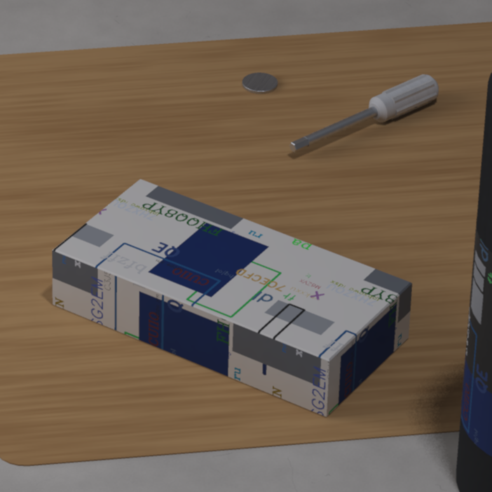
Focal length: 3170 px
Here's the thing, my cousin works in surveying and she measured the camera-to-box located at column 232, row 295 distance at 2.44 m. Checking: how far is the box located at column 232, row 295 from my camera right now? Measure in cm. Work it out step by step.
Depth = 244.0 cm (as stated)
Answer: 244.0 cm
